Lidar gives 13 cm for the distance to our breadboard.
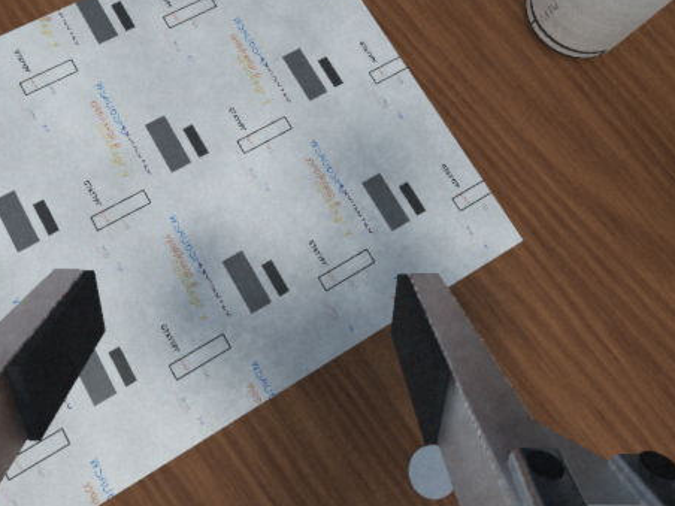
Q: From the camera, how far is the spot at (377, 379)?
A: About 21 cm
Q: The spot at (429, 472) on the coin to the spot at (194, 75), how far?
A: About 21 cm
